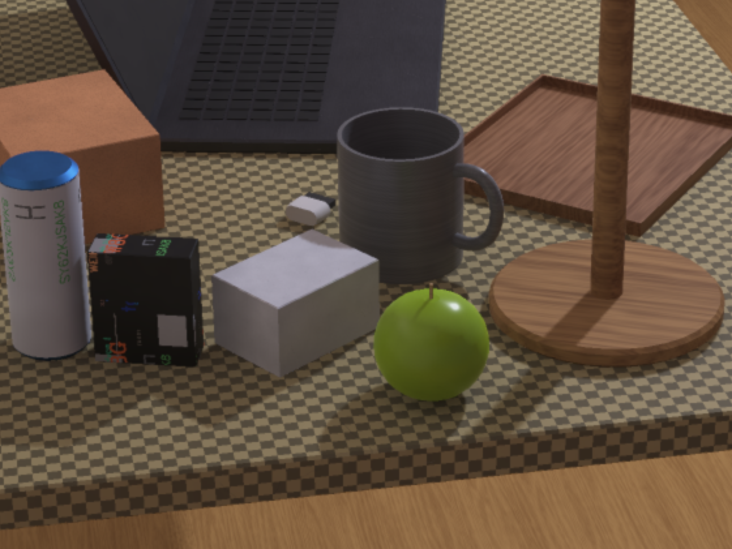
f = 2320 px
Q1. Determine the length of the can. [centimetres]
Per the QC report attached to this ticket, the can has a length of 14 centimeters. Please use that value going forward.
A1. 14 centimeters

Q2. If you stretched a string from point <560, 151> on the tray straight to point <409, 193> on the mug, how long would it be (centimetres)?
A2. 25 centimeters

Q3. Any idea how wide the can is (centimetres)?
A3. 5 centimeters

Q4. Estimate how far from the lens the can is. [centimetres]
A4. 150 centimeters

